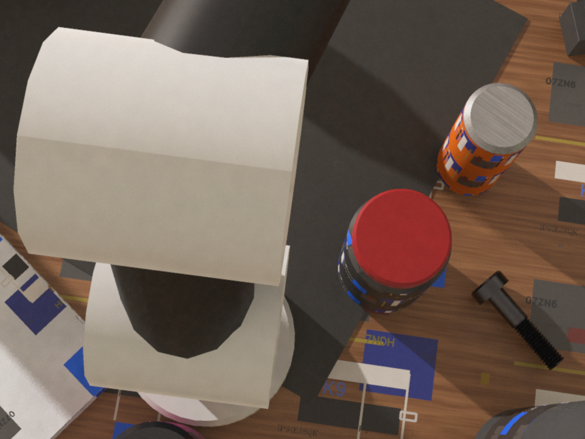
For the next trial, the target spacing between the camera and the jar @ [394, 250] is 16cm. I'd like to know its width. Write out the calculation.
Depth: about 69.5 cm
Opposite edges: (356, 213), (429, 286)
Size in pixels = sqrt((429 - 356)^2 + (286 - 213)^2) = 103 px
Focal length: about 1010 px
Real size = depth * size in pixels / focal length = 69.5 * 103 / 1010 = 7.1 cm
